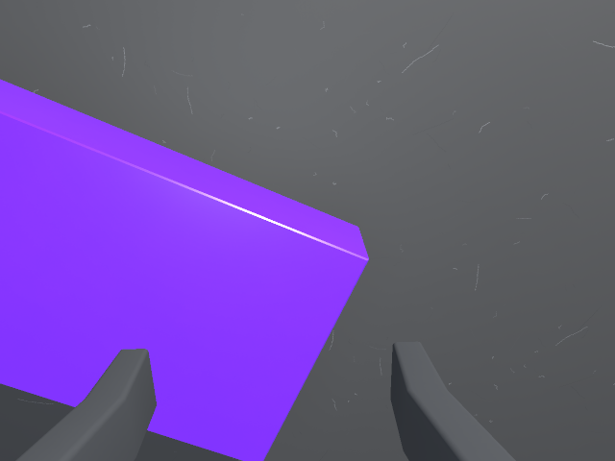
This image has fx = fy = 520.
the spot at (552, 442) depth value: 13.9 in
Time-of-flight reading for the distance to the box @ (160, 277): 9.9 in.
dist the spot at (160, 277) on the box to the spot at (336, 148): 4.4 in
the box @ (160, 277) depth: 9.9 in
